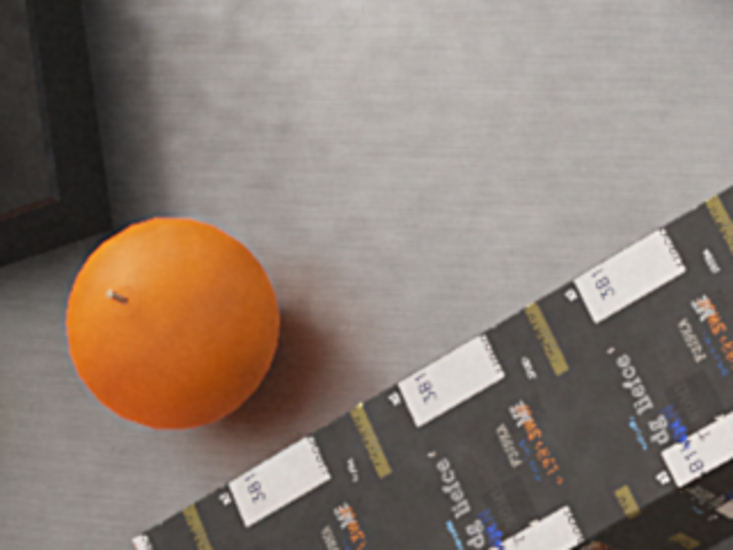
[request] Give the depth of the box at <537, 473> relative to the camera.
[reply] Roughly 66.4 cm.
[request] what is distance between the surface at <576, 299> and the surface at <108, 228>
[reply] Around 22.4 cm.
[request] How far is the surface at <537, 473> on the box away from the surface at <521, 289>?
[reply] Looks like 11.3 cm.
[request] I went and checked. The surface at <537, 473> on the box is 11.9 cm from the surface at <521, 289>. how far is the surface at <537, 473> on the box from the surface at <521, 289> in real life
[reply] The answer is 11.9 cm.
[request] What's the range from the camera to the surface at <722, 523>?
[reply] That's 73.1 cm.
